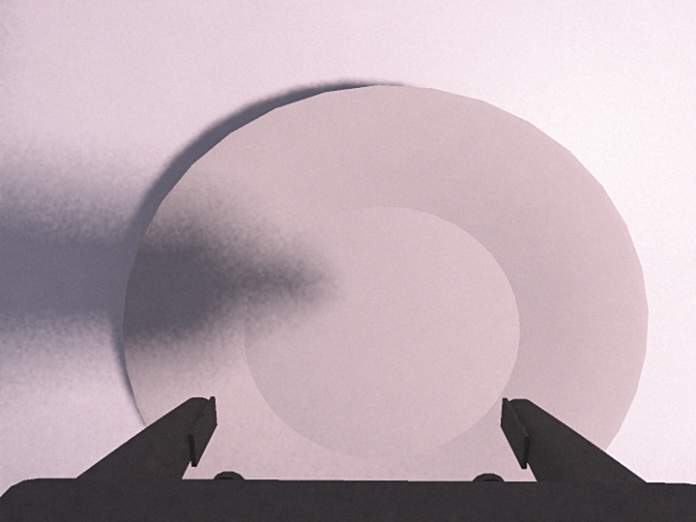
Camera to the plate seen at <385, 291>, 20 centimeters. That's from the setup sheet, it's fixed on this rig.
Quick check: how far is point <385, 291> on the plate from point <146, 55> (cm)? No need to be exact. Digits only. 12
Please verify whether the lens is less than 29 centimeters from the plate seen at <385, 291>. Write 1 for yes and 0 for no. 1
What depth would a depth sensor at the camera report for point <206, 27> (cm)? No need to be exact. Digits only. 18
